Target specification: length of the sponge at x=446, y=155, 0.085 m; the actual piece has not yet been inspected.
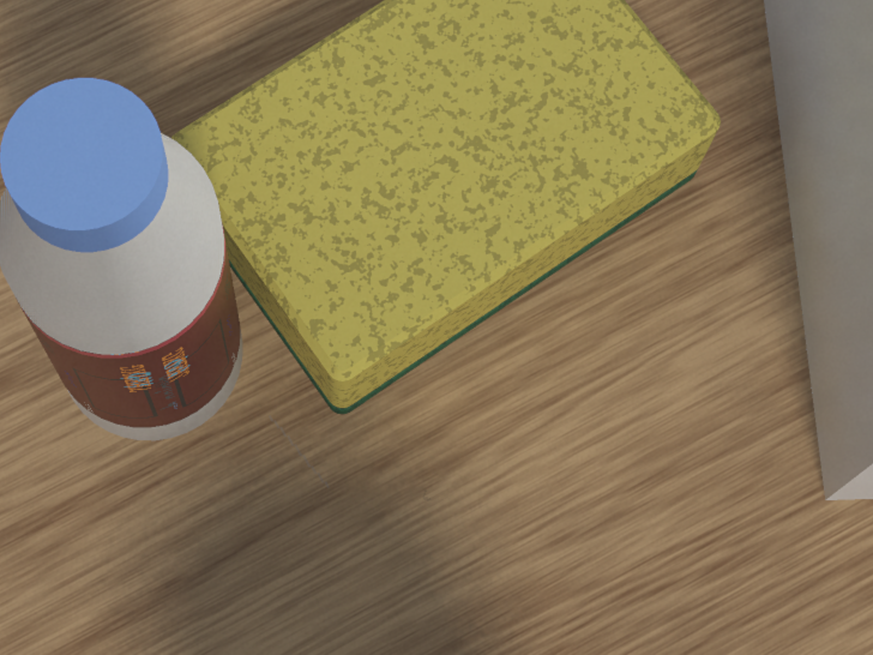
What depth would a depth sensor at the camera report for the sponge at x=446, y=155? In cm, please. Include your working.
Actual size ~ 11.8 cm
Edges: (244, 285), (638, 16)
Size in the image = sqrt((638 - 244)**2 + (285 - 16)**2) = 477 px
Focal length ~ 1910 px
Depth = focal length * actual size / size in the image = 1910 * 11.8 / 477 = 47.2 cm
